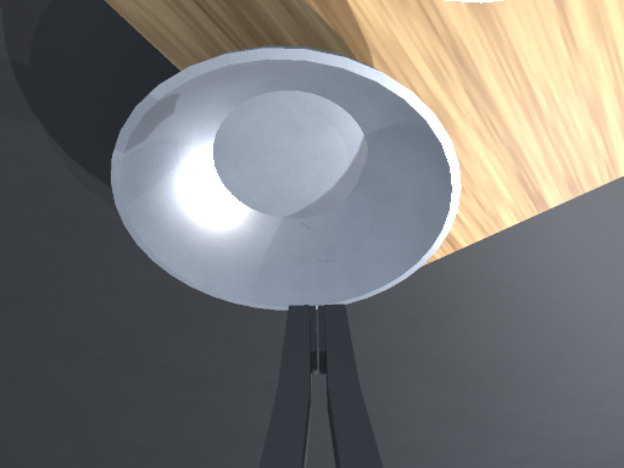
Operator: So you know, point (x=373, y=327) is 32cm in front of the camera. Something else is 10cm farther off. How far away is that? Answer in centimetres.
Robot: 42cm
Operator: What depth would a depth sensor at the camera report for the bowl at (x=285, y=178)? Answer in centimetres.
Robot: ~20.7cm
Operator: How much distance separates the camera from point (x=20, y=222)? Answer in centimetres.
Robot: ~23.5cm
